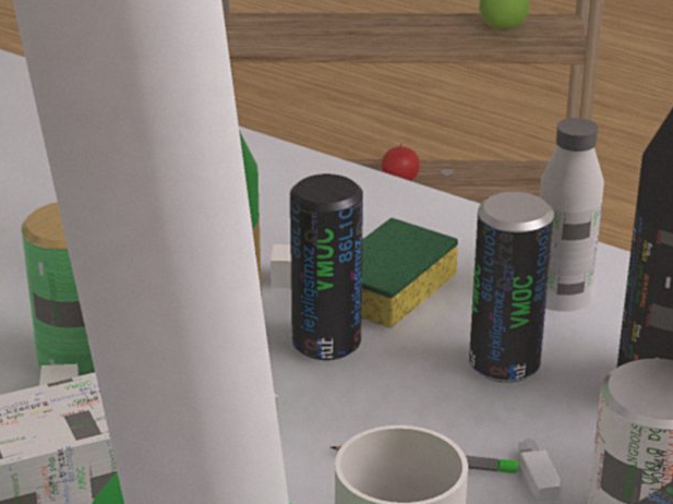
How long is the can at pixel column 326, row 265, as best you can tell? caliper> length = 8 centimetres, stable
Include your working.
Actual span = 8.0 cm (given)
So the length is 8.0 cm.
